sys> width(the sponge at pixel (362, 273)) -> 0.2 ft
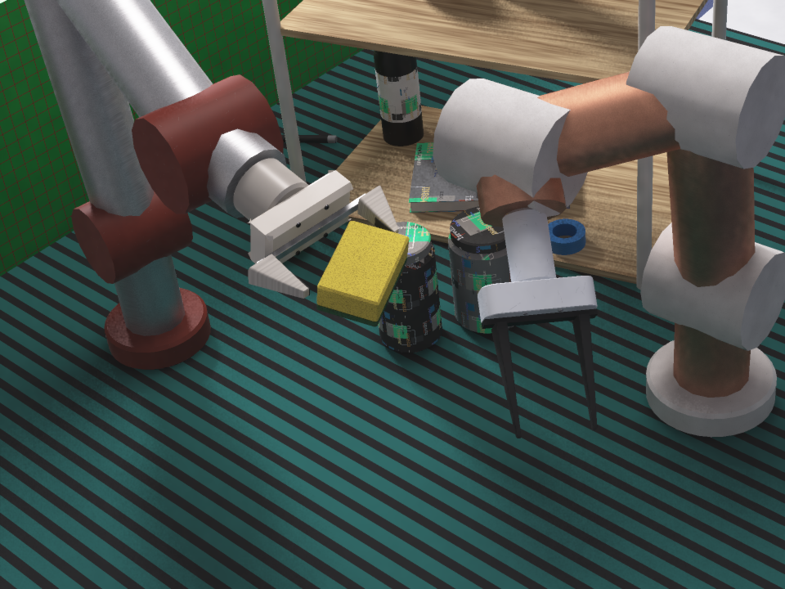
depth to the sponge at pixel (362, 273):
4.2 ft.
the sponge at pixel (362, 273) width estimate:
0.2 ft.
